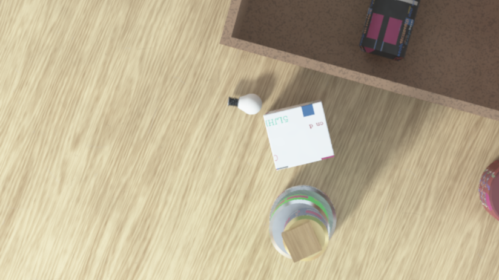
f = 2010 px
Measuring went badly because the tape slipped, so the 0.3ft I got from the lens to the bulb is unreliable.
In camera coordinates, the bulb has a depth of 8.4ft.
